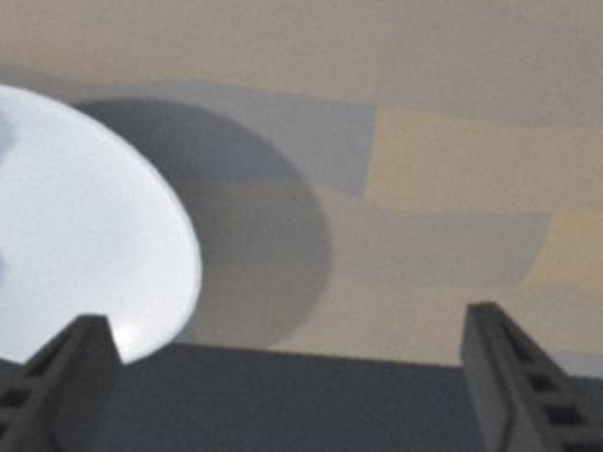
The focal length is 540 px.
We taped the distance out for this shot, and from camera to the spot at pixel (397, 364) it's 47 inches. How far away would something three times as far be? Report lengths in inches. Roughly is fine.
141 inches
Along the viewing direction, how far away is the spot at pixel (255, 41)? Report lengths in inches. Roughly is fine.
9 inches
